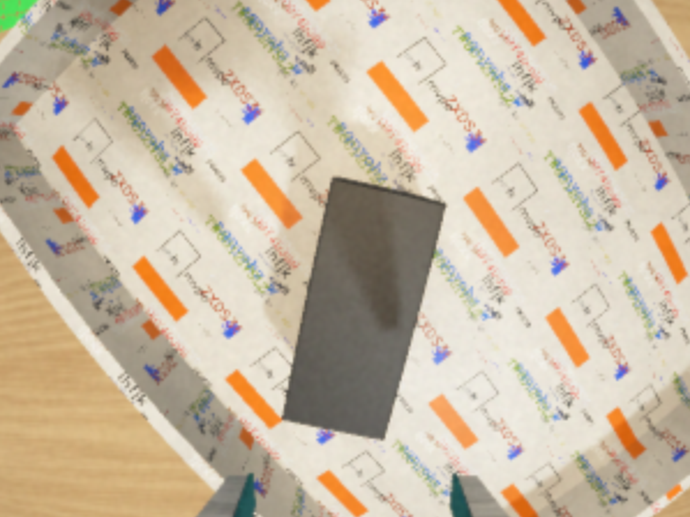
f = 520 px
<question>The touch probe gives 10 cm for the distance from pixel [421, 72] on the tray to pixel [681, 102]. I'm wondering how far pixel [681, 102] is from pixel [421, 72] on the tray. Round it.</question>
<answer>10 cm, going by the figure you gave.</answer>
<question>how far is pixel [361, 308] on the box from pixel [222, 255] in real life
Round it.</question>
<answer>8 cm</answer>
